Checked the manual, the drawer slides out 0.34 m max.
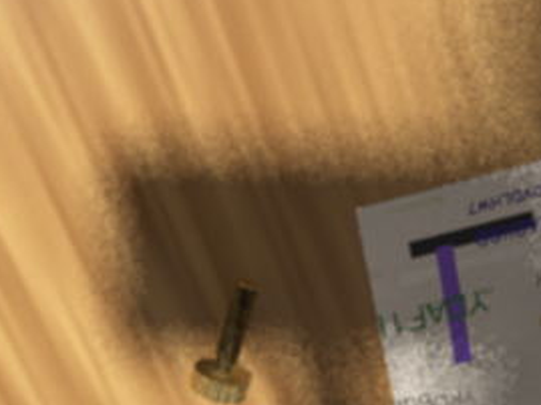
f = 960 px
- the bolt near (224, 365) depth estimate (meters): 0.189
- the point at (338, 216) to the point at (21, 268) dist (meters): 0.064
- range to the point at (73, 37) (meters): 0.176
